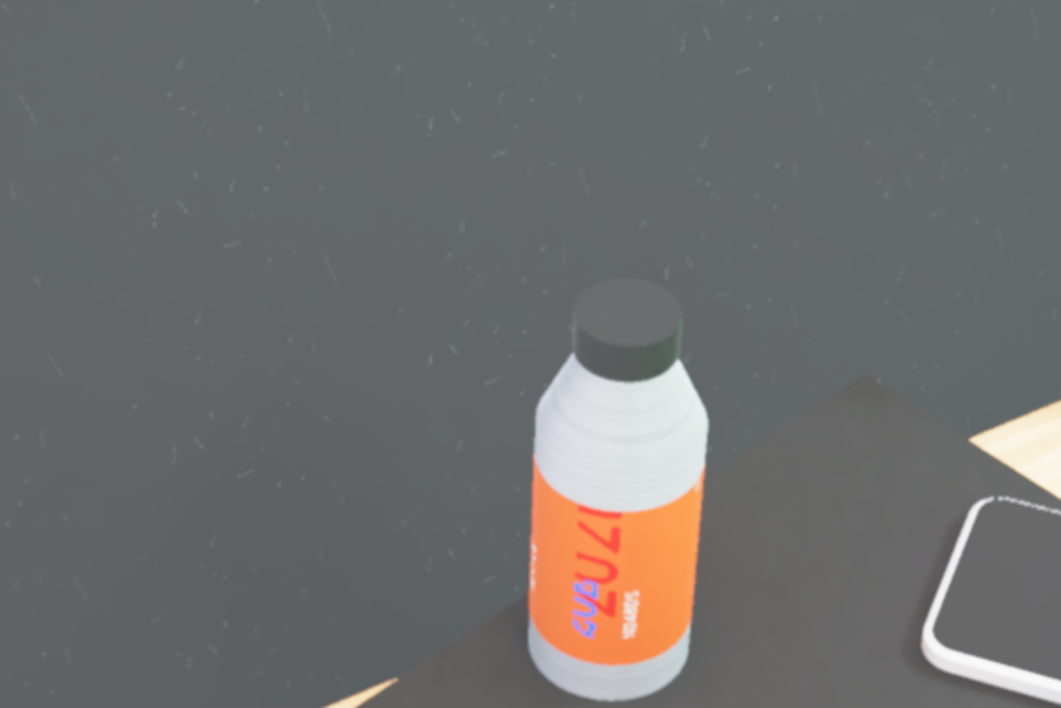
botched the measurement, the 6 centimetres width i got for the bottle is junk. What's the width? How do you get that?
Distance from the camera ≈ 81.1 cm
Endpoints: (535, 485), (701, 493)
Span in the image = √((701 − 535)² + (493 − 485)²) = 166 px
Focal length ≈ 2840 px
Actual span = distance from the camera × span in the image ÷ focal length = 81.1 × 166 ÷ 2840 = 4.7 cm
